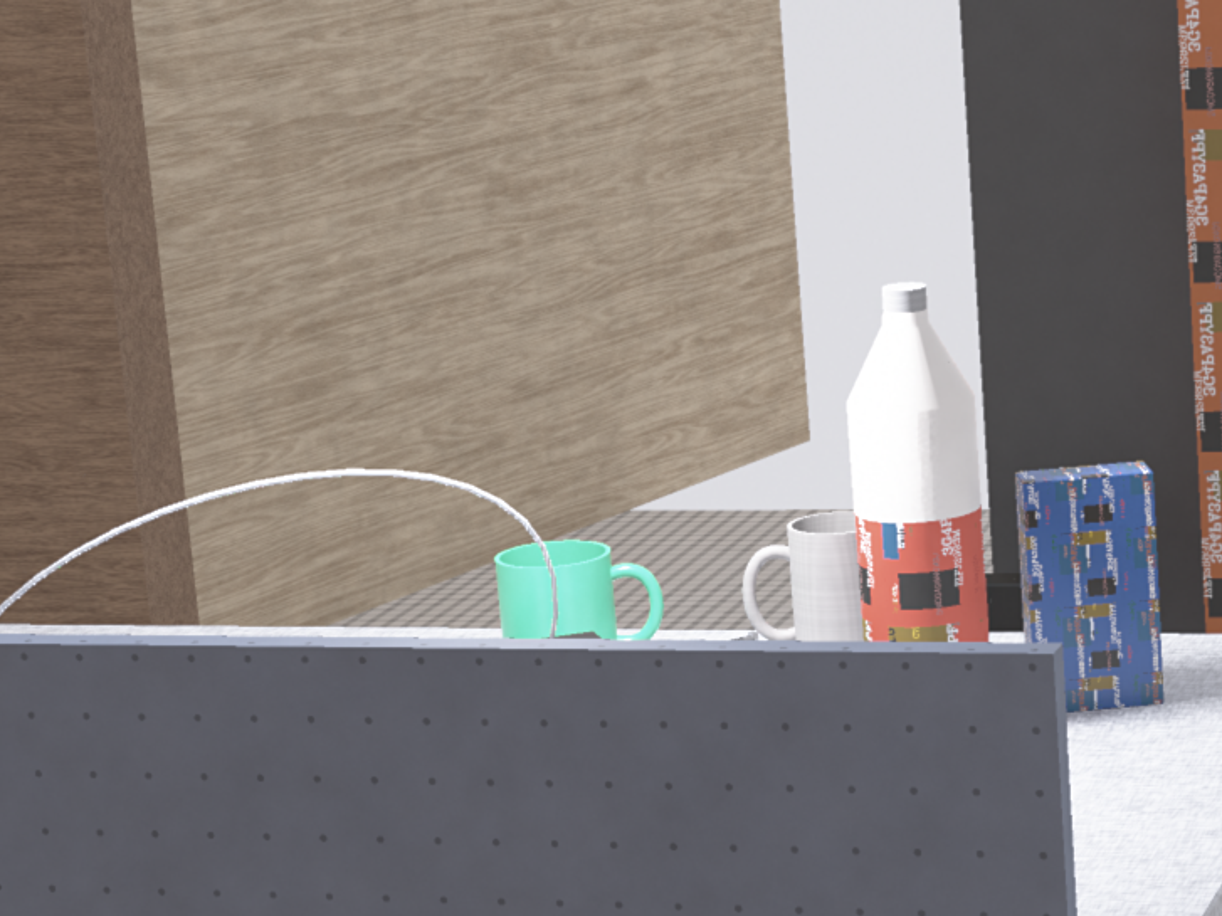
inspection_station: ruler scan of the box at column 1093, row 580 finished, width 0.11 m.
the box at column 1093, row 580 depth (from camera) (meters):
3.28
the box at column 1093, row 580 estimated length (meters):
0.2
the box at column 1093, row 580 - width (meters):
0.11
